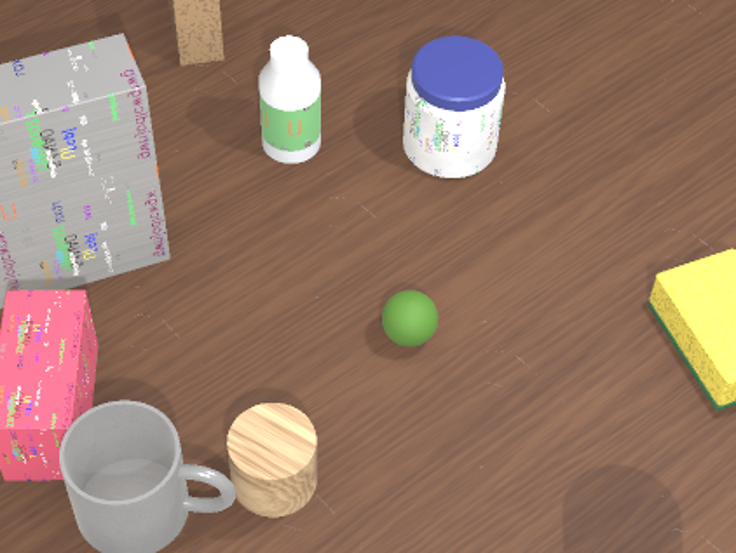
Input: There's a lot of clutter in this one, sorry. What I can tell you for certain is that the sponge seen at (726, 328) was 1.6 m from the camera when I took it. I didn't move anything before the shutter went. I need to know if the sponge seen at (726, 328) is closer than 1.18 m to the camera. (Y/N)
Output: N
